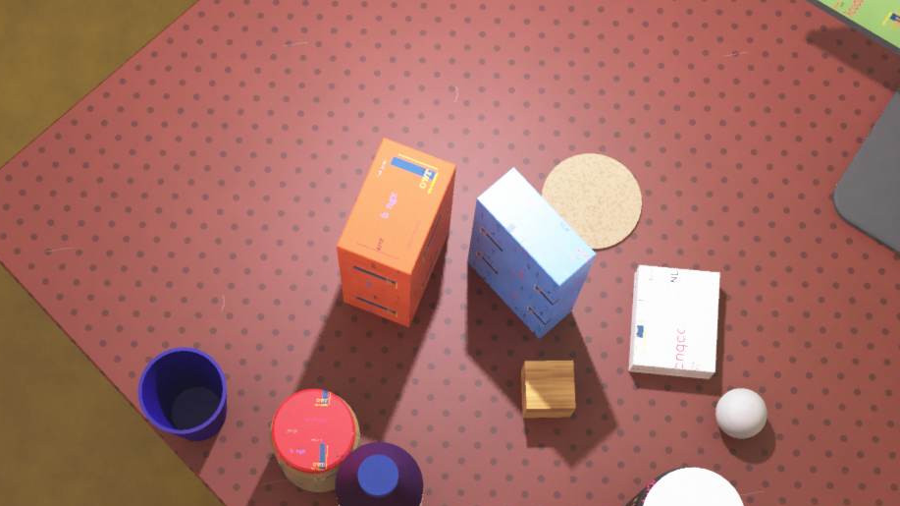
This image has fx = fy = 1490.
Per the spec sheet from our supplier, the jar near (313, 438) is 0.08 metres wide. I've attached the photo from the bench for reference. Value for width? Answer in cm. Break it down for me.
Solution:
Actual size = 8.0 cm (your figure)
So the width is 8.0 cm.
